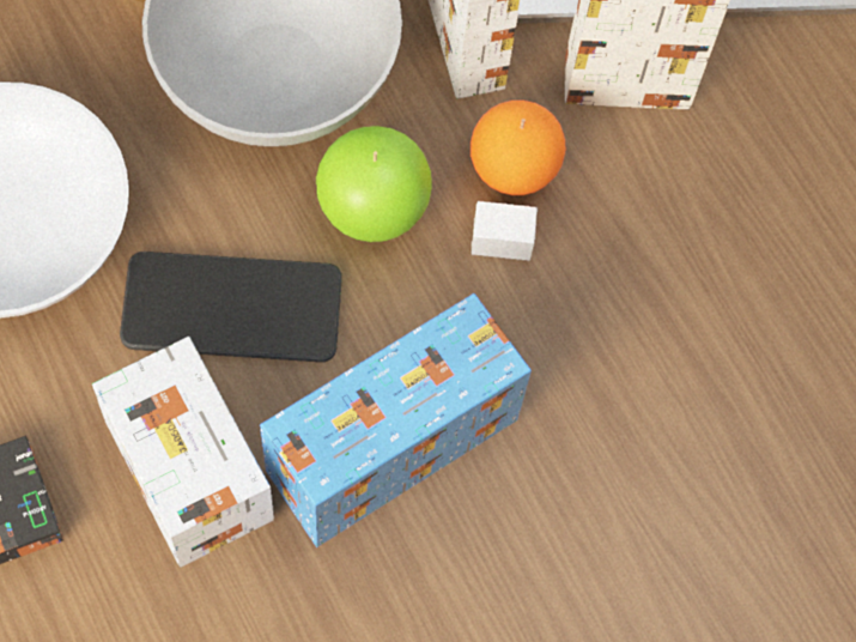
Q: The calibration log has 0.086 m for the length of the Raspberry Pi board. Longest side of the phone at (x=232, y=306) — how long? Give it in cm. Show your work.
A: Depth: about 130.8 cm
Endpoints: (123, 299), (339, 313)
Size in the image = sqrt((339 - 123)^2 + (313 - 299)^2) = 216 px
Focal length: about 1870 px
Real size = depth * size in the image / focal length = 130.8 * 216 / 1870 = 15.1 cm
